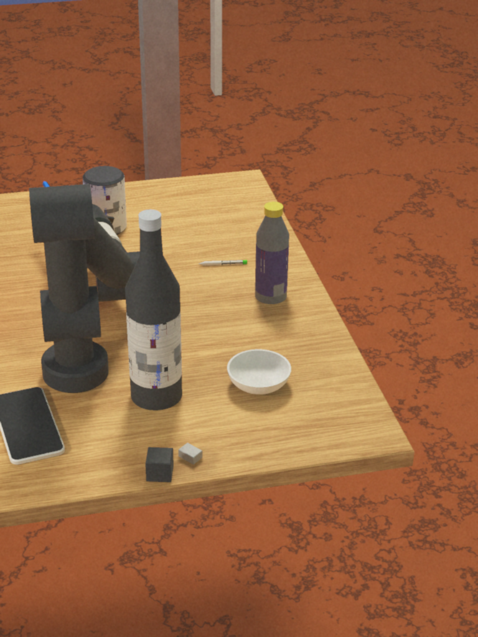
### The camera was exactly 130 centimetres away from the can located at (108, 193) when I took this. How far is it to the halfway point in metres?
0.65m

